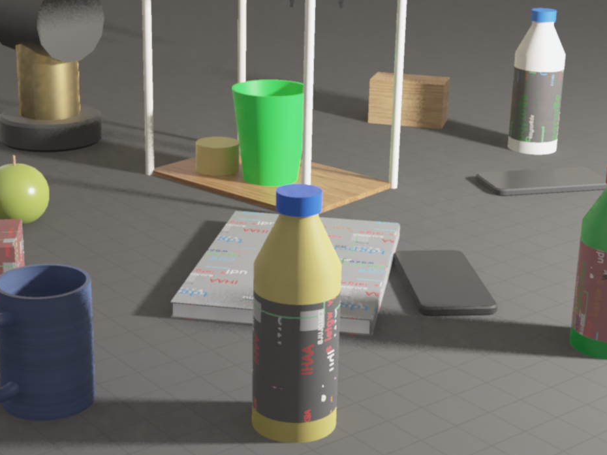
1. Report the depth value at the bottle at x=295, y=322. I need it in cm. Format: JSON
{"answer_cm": 75.8}
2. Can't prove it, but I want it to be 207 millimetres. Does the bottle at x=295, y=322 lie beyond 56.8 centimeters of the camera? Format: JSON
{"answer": true}
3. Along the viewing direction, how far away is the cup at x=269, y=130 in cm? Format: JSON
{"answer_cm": 128.6}
